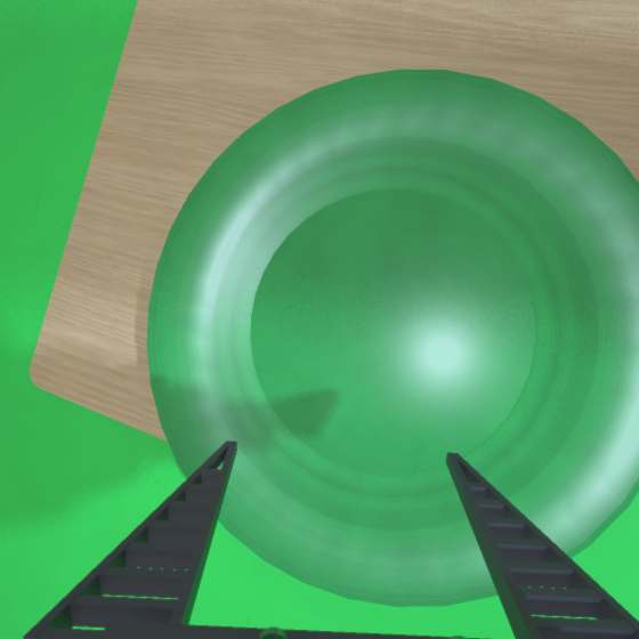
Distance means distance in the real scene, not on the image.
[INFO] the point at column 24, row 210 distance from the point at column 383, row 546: 310 mm
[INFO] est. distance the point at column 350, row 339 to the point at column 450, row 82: 132 mm
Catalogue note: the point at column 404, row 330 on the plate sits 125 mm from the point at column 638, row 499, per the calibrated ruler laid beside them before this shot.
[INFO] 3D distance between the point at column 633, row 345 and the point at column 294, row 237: 165 mm
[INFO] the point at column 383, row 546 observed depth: 220 mm
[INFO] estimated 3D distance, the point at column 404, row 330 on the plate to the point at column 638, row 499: 125 mm
